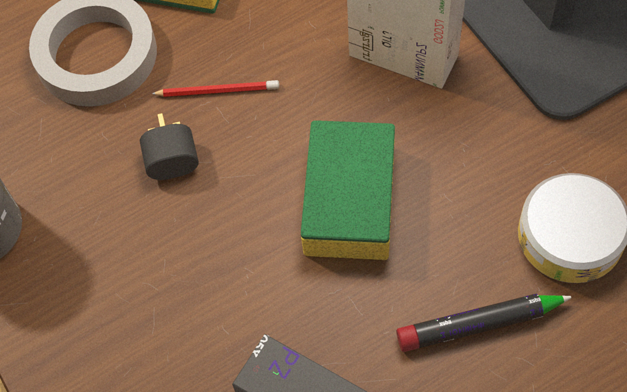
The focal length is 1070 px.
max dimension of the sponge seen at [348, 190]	113 mm
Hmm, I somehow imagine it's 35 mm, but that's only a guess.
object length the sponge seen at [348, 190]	113 mm
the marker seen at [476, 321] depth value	823 mm
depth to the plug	889 mm
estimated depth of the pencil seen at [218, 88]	948 mm
